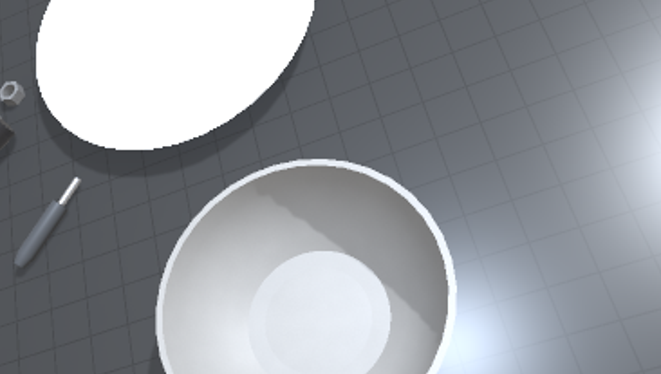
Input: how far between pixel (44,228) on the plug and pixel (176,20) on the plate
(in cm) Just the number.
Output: 14.5
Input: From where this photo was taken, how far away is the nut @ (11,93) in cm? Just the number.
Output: 40.1
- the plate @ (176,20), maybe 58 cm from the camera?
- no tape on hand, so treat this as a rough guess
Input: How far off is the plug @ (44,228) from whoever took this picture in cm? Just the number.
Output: 33.8
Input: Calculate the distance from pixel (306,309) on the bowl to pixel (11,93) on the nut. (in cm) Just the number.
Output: 25
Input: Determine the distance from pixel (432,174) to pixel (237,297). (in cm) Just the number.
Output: 11
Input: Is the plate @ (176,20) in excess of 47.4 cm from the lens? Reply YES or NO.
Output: NO
